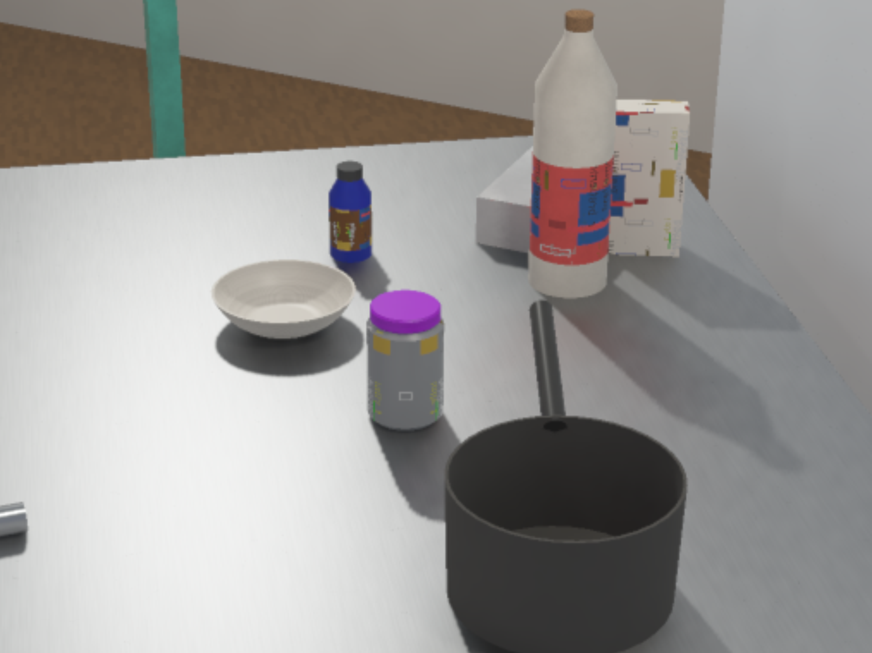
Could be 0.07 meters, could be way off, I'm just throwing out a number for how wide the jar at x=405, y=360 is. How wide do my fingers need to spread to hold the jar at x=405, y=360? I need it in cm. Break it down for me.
Depth: about 184.6 cm
Opposite edges: (367, 360), (442, 360)
Span in pixels = 442 - 367 = 75 px
Focal length: about 1930 px
Real span = depth * span in pixels / focal length = 184.6 * 75 / 1930 = 7.2 cm
